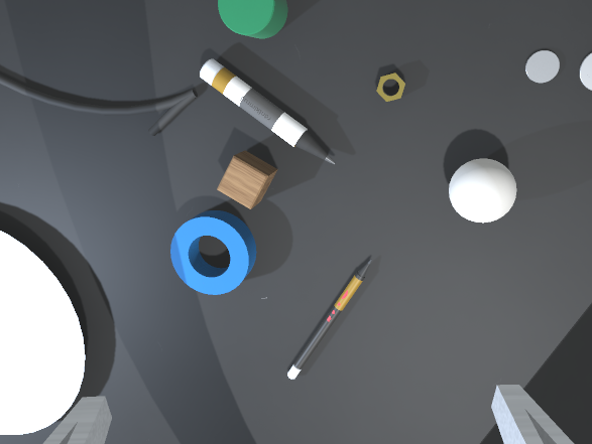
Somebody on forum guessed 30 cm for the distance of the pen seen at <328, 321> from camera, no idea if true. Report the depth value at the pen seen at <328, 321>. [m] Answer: approx. 0.378 m
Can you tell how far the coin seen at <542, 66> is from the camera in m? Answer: approx. 0.307 m
